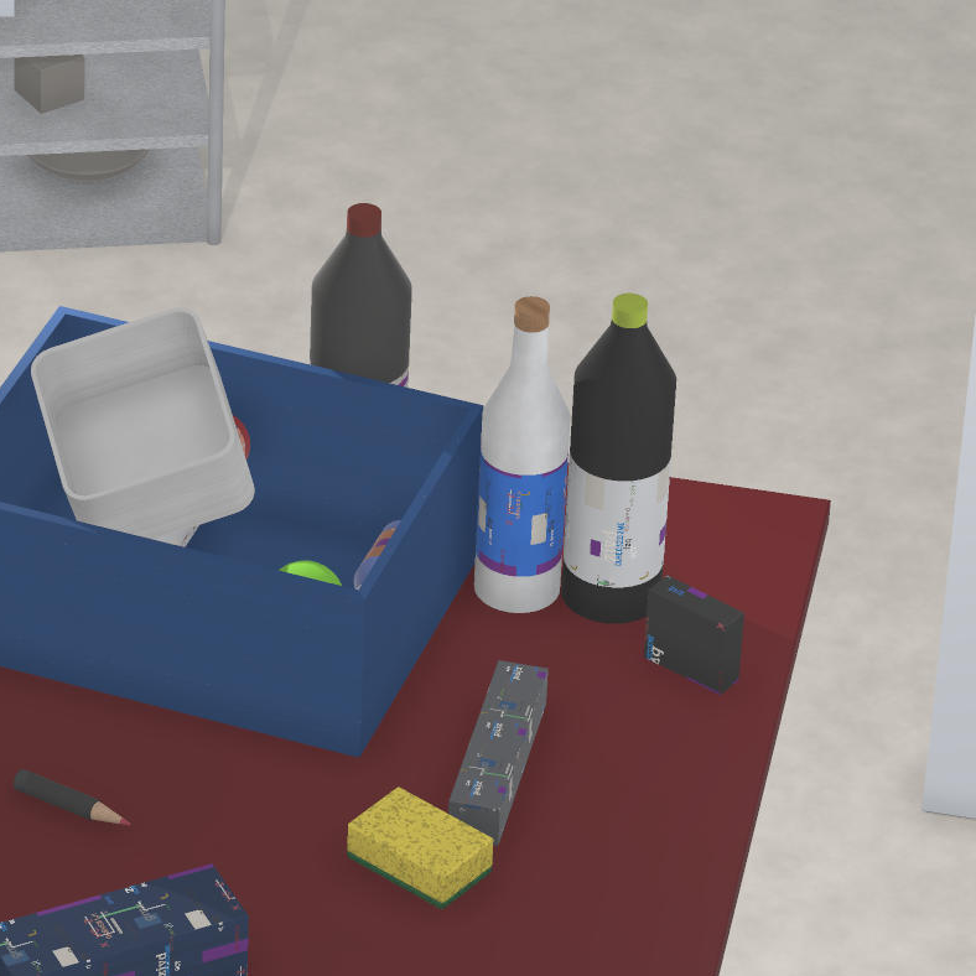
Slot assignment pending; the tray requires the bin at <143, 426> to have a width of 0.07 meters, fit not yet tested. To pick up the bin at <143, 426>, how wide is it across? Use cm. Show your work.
Depth ≈ 520.8 cm
Edge pixels: (55, 458), (228, 402)
Apparent size = √((228 - 55)² + (458 - 402)²) = 182 px
Focal length ≈ 5980 px
Actual size = depth × apparent size / focal length = 520.8 × 182 / 5980 = 15.9 cm
